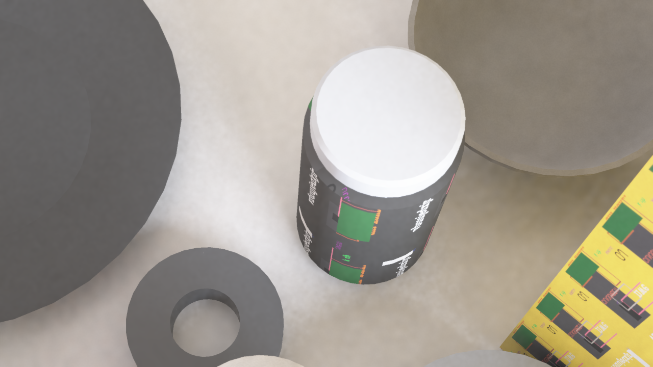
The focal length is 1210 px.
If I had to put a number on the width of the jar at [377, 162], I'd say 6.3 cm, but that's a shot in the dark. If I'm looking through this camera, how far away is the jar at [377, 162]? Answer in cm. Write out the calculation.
Real span ≈ 6.3 cm
Opposite edges: (300, 159), (456, 171)
Apparent span = √((456 - 300)² + (171 - 159)²) = 156 px
Depth = focal length × real span / apparent span = 1210 × 6.3 / 156 = 48.9 cm
